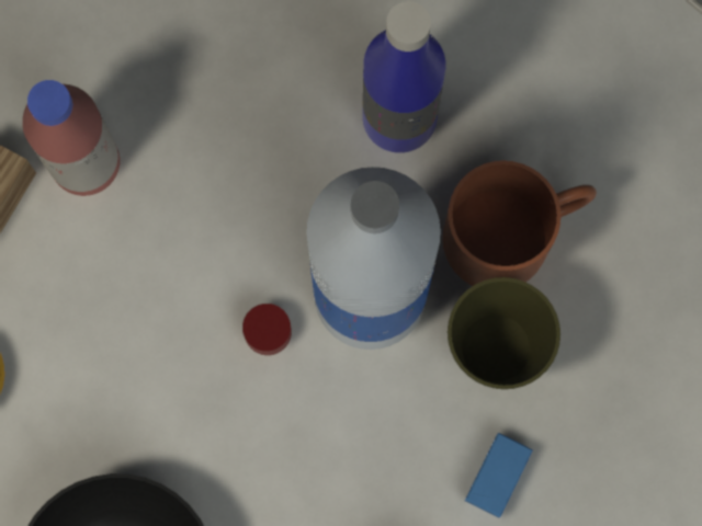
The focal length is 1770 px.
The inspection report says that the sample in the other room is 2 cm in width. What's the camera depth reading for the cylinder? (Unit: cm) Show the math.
Physical size ≈ 3.7 cm
Edge pixels: (242, 329), (291, 329)
Size in pixels = 291 − 242 = 49 px
Depth = focal length × physical size ÷ size in pixels = 1770 × 3.7 ÷ 49 = 133.7 cm
